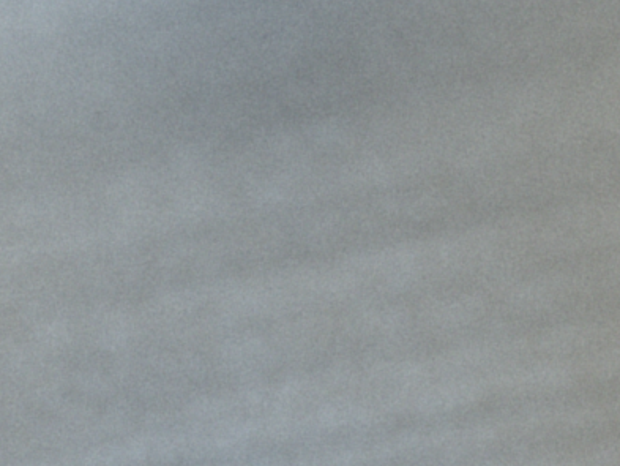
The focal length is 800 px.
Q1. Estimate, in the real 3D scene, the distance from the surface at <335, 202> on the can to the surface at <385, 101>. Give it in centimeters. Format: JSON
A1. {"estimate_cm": 0.5}

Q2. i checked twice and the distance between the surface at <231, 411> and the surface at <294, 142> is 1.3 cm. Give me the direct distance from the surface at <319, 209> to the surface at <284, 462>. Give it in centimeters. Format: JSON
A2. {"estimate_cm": 1.3}

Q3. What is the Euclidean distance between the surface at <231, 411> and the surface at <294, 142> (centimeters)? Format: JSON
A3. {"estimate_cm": 1.3}

